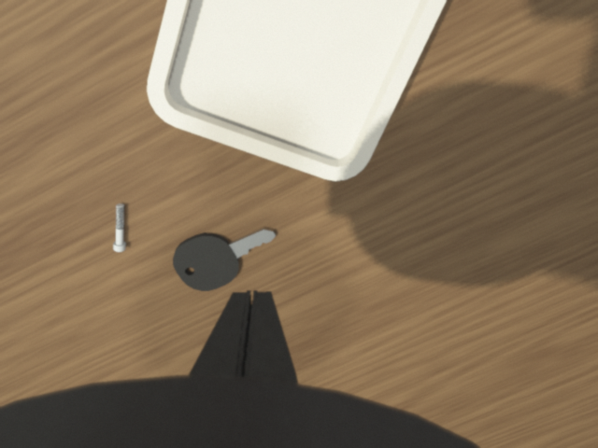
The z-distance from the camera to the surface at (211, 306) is 0.21 meters.
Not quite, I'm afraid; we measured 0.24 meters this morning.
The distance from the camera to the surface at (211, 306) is 0.24 meters.
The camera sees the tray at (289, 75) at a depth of 0.19 meters.
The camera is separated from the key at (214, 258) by 0.22 meters.
